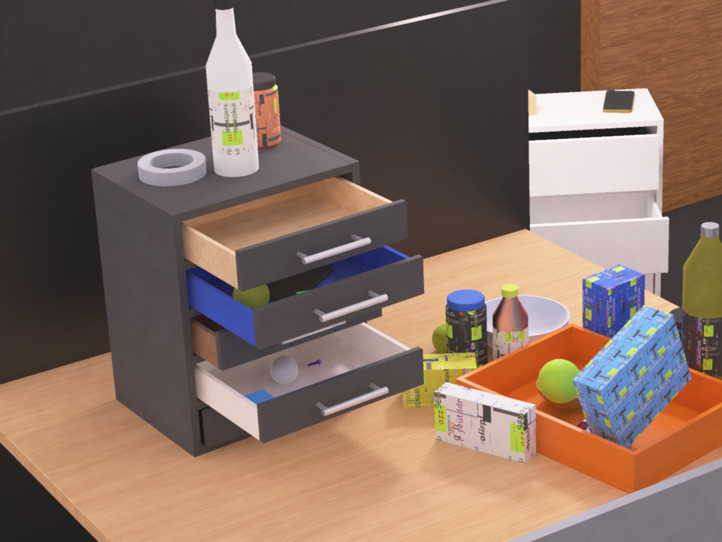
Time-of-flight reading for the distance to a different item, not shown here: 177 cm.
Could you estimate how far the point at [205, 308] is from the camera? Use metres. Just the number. 3.19
